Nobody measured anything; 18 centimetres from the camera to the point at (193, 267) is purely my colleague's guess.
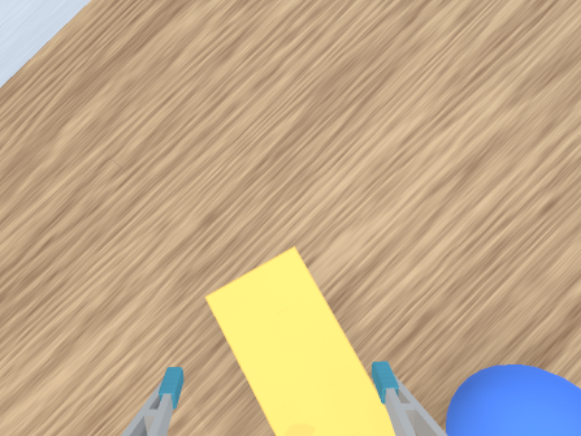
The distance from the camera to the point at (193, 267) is 23.4 centimetres.
